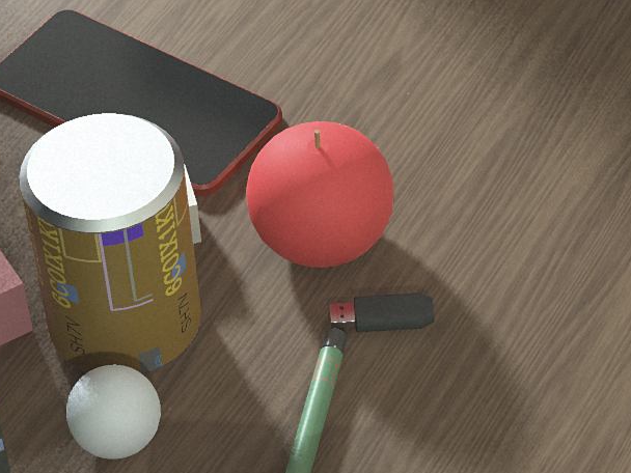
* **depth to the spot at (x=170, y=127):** 1134 mm.
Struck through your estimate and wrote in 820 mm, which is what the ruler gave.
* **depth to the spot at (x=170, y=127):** 820 mm.
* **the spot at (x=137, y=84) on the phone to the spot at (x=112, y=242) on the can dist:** 155 mm.
